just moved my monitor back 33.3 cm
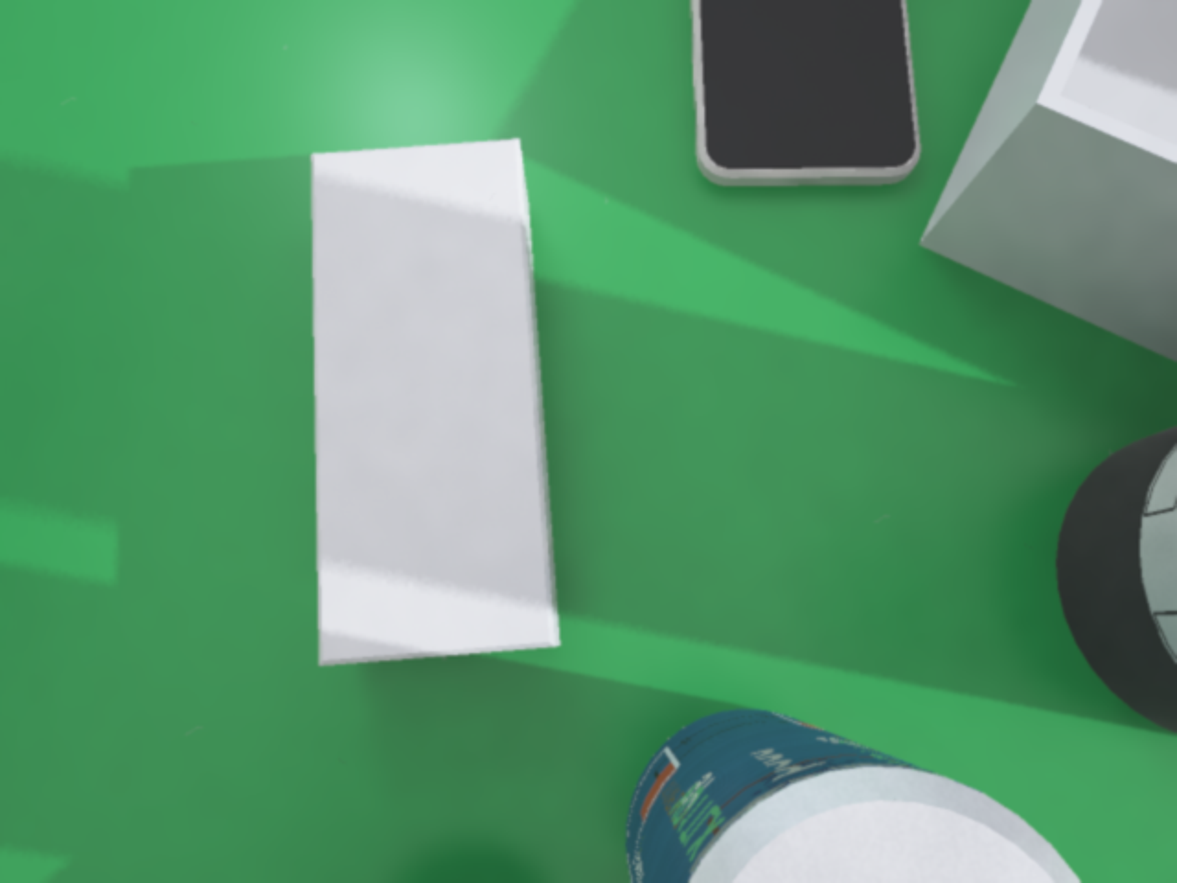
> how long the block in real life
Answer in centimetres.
approximately 13.3 cm
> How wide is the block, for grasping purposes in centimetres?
approximately 5.7 cm
